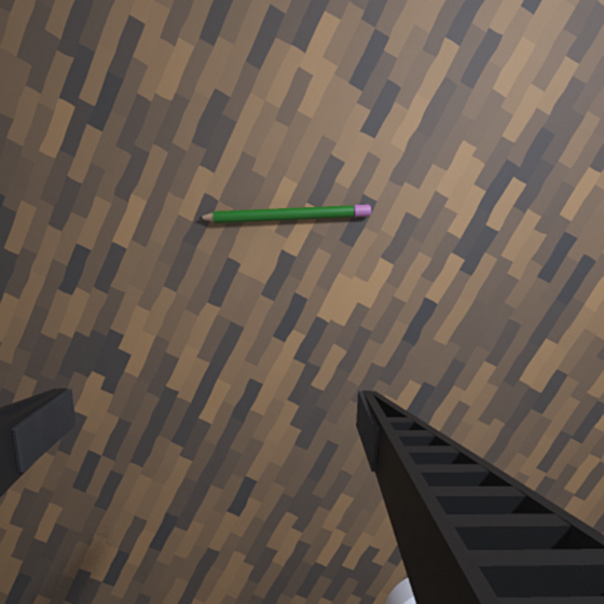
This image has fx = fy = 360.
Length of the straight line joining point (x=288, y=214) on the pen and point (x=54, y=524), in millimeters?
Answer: Estimated: 326 mm.
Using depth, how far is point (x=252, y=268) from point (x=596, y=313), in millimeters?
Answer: I'd say 271 mm.
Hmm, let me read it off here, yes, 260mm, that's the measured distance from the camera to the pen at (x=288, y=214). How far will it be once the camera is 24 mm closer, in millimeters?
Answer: It works out to 236 mm.
